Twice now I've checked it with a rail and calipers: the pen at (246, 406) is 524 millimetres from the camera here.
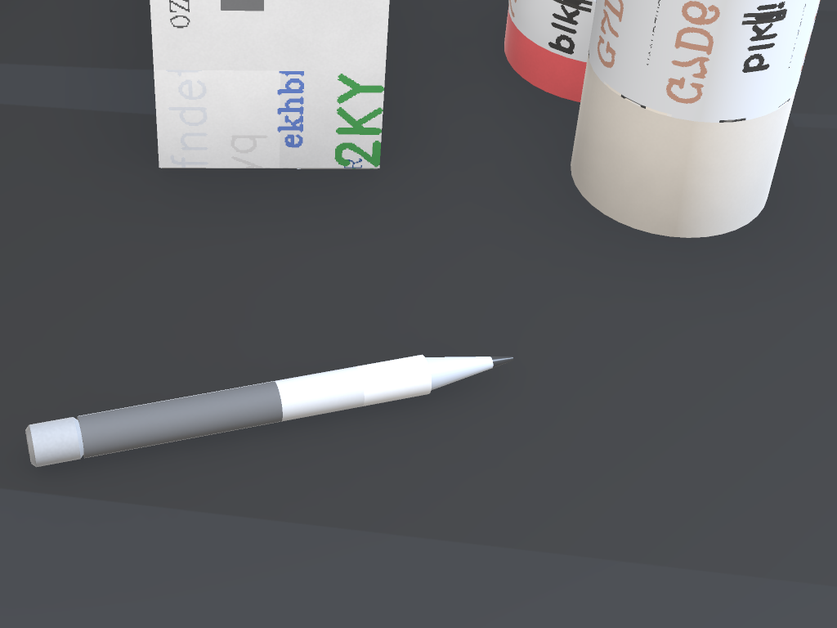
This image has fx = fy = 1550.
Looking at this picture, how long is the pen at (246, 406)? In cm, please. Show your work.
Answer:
Distance from the camera ≈ 52.4 cm, as given
Endpoints: (27, 446), (512, 358)
Size in the image = √((512 - 27)² + (446 - 358)²) = 493 px
Real size = distance from the camera · size in the image / focal length = 52.4 · 493 / 1550 = 16.7 cm
